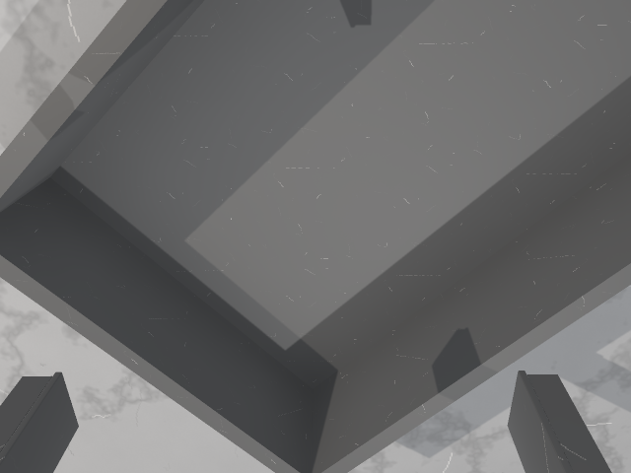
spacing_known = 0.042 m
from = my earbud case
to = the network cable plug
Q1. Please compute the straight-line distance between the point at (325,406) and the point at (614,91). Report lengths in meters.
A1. About 0.196 m.

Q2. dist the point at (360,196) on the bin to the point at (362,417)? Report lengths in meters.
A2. Around 0.1 m, point to point.

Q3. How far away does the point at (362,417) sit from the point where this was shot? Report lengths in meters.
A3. The depth is 0.239 m.

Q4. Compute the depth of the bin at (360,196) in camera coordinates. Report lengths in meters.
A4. 0.239 m.

